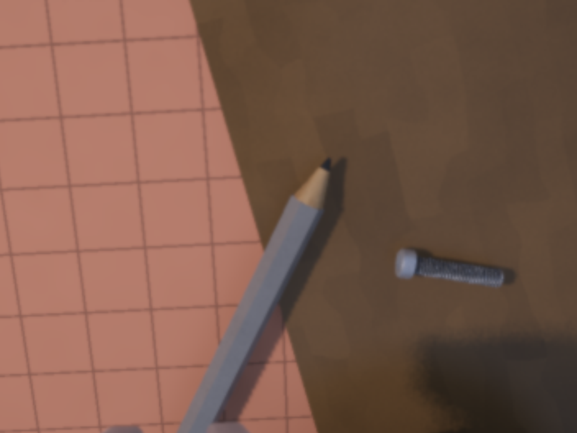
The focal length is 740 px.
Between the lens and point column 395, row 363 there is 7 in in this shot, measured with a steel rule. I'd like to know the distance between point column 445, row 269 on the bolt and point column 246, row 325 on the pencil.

The 3D distance between point column 445, row 269 on the bolt and point column 246, row 325 on the pencil comes to 1.8 in.

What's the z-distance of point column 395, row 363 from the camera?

In camera coordinates, point column 395, row 363 has a depth of 7 in.

